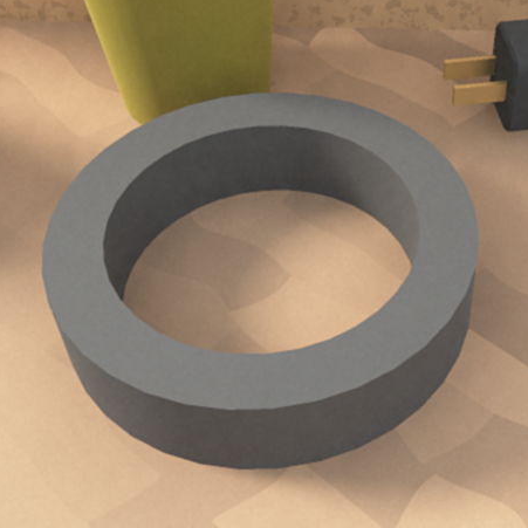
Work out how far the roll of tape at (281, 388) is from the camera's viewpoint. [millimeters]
201 mm

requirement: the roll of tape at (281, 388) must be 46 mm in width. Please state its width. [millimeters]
99 mm

